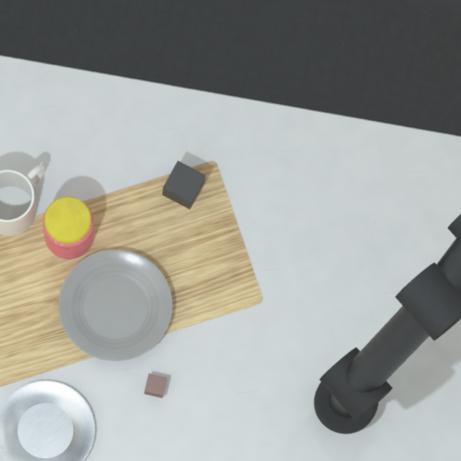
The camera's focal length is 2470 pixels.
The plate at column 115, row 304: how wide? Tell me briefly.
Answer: 0.17 meters or so.
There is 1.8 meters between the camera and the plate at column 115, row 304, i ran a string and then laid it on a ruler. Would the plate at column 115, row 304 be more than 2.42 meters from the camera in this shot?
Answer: No.
